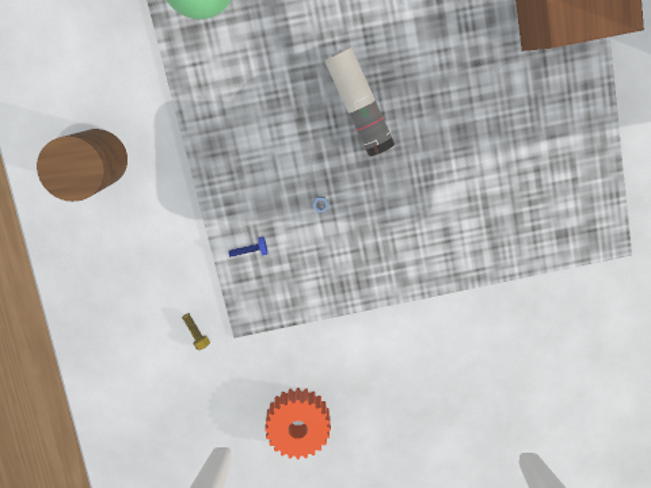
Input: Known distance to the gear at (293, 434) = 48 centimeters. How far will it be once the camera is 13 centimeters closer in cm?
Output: 35 centimeters
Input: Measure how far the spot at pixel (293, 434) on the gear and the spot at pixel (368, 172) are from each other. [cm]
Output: roughly 18.6 centimeters
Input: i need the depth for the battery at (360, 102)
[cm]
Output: roughly 42.1 centimeters
